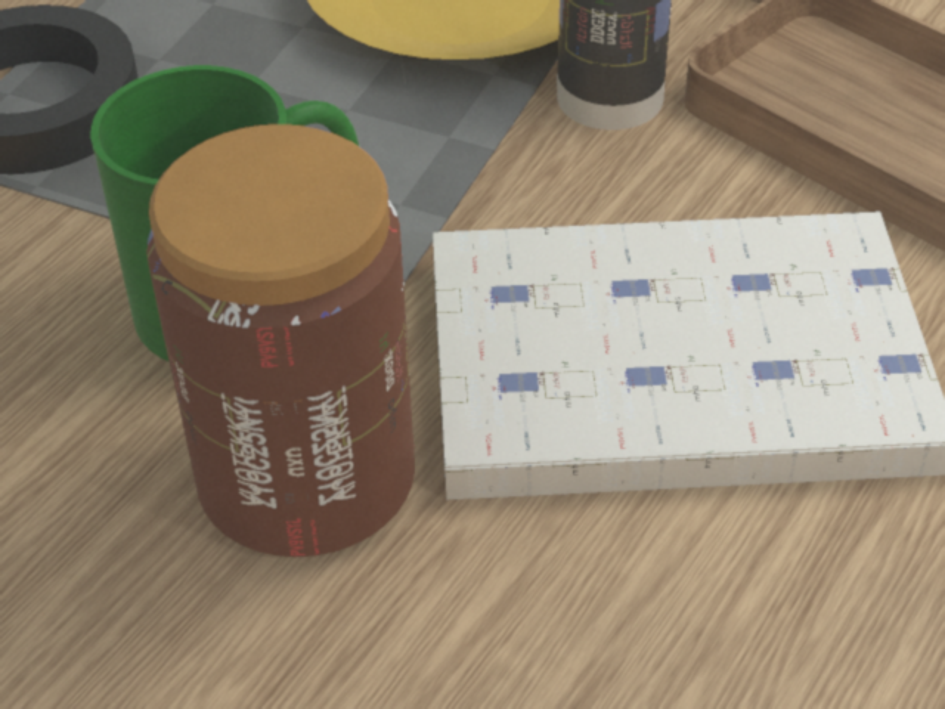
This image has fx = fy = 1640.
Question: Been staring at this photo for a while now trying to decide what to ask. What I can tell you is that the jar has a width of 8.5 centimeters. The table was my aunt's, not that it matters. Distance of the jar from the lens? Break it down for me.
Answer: Actual size: about 8.5 cm (from the question)
Opposite edges: (170, 364), (404, 317)
Size in pixels = sqrt((404 - 170)^2 + (364 - 317)^2) = 239 px
Depth = focal length * actual size / size in pixels = 1640 * 8.5 / 239 = 58.3 cm
